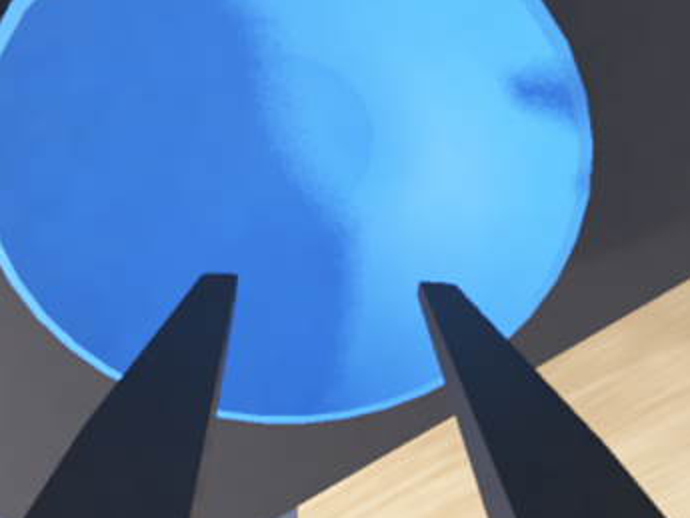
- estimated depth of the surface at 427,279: 18.3 cm.
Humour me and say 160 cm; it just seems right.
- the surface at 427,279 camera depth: 18.3 cm.
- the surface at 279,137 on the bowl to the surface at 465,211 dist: 6.5 cm.
